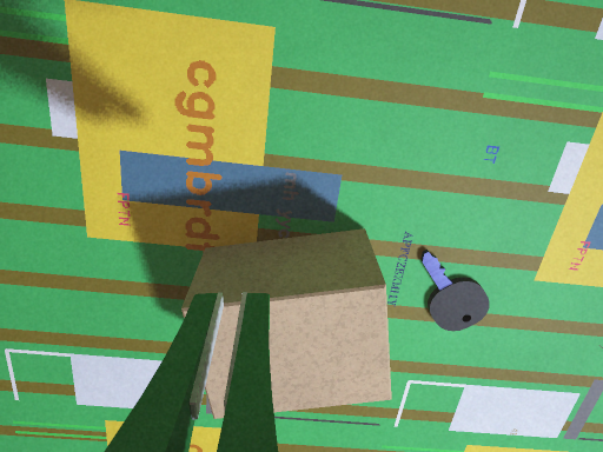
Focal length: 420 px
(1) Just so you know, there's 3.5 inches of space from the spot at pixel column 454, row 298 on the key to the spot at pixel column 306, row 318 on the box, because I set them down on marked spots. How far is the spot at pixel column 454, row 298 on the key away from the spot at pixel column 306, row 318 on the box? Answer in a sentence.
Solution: The spot at pixel column 454, row 298 on the key and the spot at pixel column 306, row 318 on the box are 3.5 inches apart.
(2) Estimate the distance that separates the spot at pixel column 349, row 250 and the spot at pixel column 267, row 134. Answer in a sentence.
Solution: The segment joining the spot at pixel column 349, row 250 and the spot at pixel column 267, row 134 has a length of 2.3 inches.
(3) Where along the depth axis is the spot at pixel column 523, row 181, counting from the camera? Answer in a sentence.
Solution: The camera is separated from the spot at pixel column 523, row 181 by 7.3 inches.
